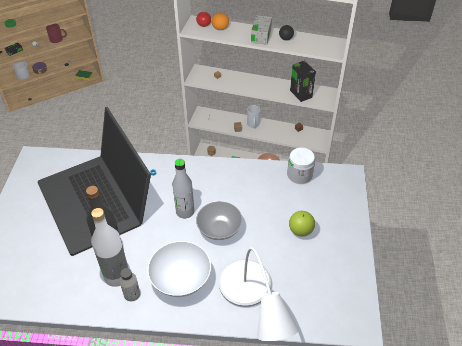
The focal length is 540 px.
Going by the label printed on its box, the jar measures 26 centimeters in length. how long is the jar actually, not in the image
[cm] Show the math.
Actual size = 26.0 cm (your figure)
There's nothing to calculate: the length is 26.0 cm.
